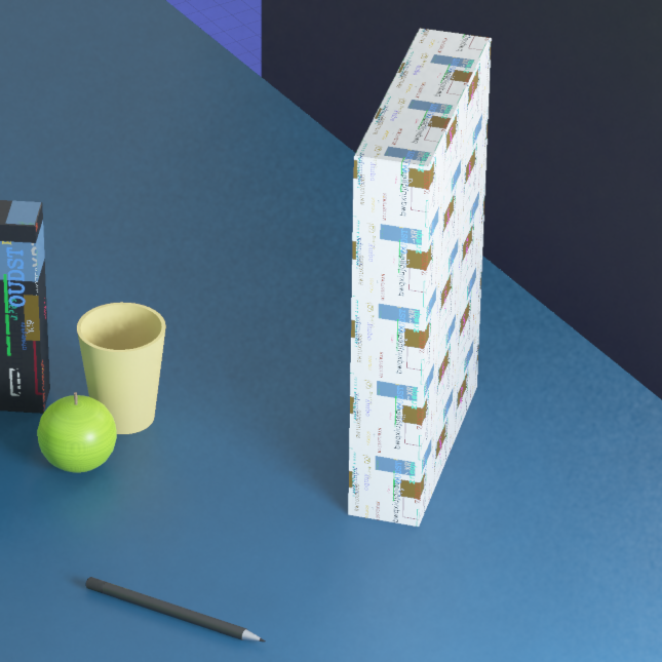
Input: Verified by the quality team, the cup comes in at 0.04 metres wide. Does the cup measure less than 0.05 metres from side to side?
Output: Yes.
